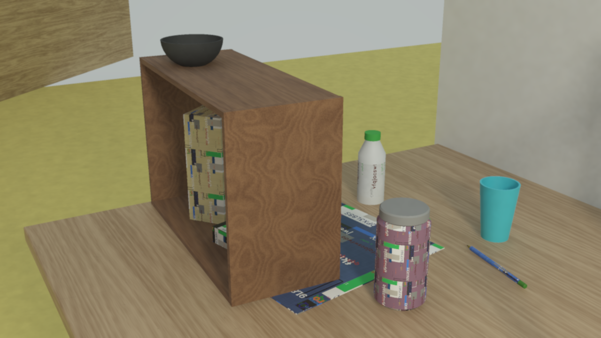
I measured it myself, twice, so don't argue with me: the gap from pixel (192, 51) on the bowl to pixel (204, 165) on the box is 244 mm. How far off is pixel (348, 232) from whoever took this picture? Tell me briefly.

Depth: 1479 mm.

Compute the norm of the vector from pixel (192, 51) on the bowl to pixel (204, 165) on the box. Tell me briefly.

From what you told me, 244 mm.

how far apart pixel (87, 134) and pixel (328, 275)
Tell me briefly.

4087 mm

